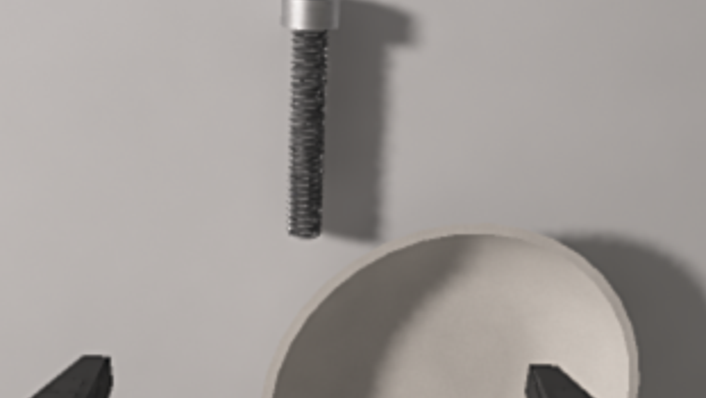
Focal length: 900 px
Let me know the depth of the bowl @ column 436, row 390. 28.1 cm
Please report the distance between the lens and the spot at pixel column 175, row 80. 23.8 cm
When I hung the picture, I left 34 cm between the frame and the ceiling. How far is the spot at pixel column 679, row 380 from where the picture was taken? 30.3 cm
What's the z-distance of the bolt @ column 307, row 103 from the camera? 23.5 cm
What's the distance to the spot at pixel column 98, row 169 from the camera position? 24.1 cm
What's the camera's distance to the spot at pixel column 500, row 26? 25.1 cm
